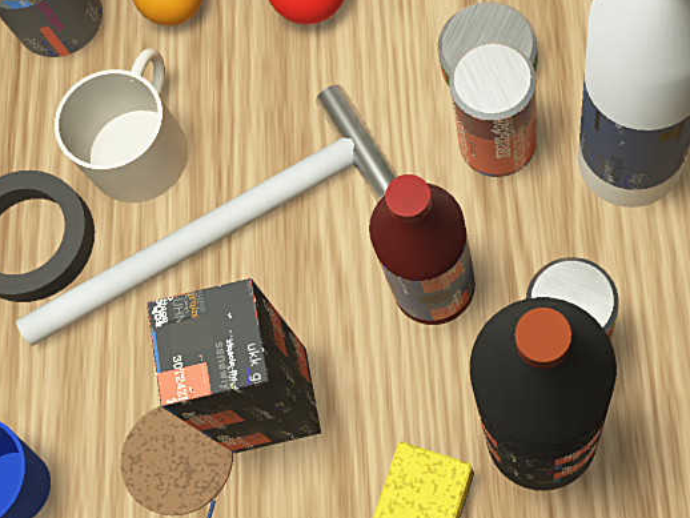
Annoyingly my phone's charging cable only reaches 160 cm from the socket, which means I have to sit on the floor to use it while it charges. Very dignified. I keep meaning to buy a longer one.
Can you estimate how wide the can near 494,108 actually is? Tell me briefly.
For the can near 494,108, the width is 6.2 cm.

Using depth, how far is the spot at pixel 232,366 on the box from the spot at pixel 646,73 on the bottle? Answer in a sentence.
Measured point to point, the spot at pixel 232,366 on the box and the spot at pixel 646,73 on the bottle are 32.6 cm apart.

